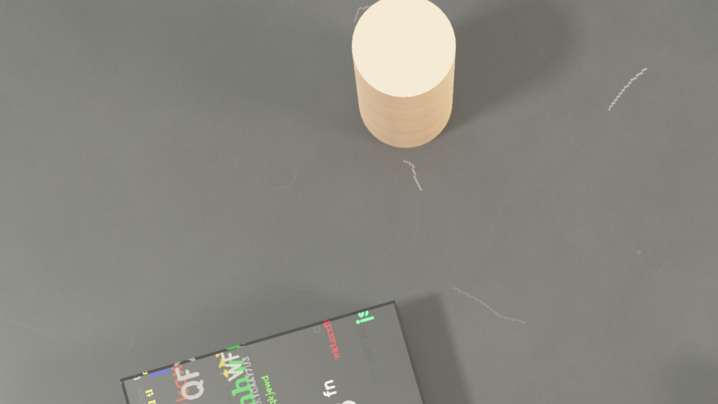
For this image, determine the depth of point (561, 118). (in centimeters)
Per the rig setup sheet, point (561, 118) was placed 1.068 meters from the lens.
106.8 centimeters
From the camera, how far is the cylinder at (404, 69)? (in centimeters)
around 96.4 centimeters
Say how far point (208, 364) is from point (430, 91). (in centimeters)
around 12.3 centimeters
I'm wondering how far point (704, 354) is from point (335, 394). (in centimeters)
around 12.8 centimeters
